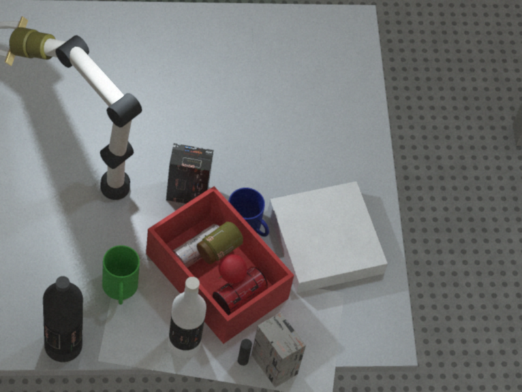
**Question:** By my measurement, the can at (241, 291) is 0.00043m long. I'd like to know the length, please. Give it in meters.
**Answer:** About 0.13m, going by the photo. Is 0.00043m a typo?

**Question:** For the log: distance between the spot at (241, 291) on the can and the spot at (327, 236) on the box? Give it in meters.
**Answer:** Around 0.27m.

